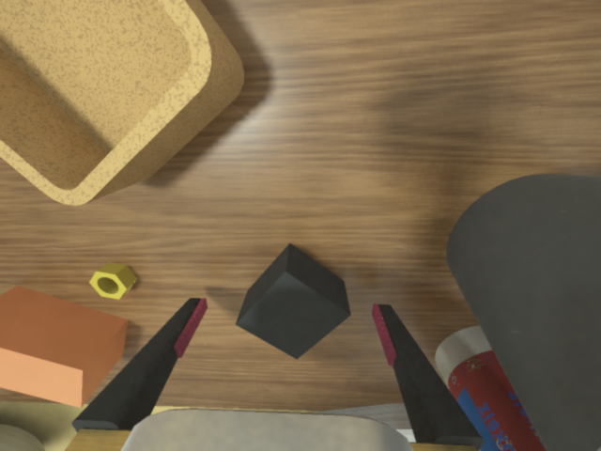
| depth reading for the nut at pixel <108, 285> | 126mm |
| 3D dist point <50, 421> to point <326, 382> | 230mm |
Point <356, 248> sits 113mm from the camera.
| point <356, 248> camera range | 113mm |
